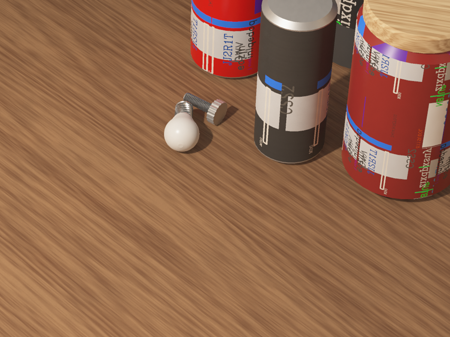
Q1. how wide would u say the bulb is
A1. 24 mm

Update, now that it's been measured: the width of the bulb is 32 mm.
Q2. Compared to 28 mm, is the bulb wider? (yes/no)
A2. yes

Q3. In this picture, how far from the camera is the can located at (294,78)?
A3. 1473 mm

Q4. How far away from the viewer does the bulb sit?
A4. 1547 mm

